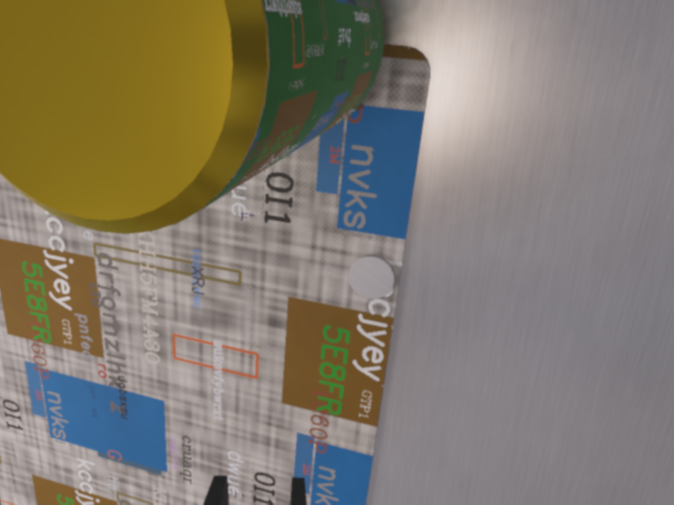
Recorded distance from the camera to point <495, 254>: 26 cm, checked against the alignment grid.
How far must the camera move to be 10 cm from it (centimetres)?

16

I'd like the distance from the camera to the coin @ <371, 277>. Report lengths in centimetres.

27.3

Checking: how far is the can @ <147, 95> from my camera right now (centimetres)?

10.5

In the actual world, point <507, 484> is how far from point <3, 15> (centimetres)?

31.1

